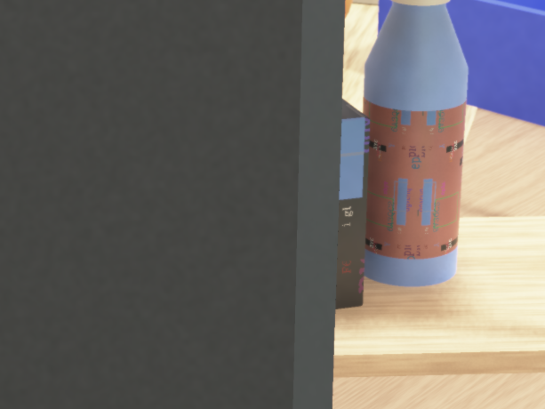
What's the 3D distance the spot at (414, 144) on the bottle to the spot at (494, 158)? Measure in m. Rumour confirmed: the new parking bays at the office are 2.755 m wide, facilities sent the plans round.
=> 0.264 m.
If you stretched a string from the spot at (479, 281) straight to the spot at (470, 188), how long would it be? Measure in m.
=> 0.174 m.
